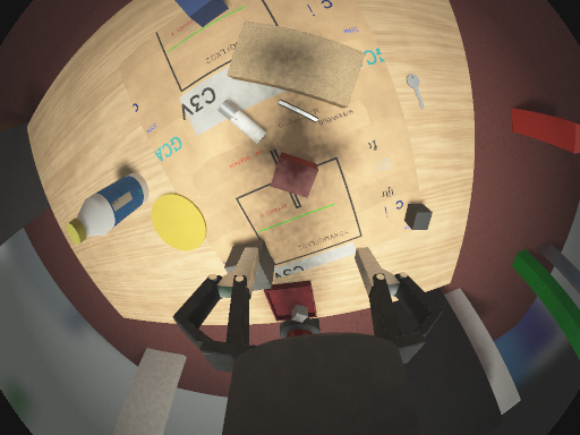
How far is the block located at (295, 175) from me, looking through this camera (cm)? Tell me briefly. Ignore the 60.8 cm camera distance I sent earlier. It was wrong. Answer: Close to 23.3 cm.
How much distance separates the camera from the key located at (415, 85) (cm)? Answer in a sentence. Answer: The camera is 20 cm from the key located at (415, 85).
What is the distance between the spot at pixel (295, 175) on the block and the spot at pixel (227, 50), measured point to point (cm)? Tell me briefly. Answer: Around 18.2 cm, point to point.
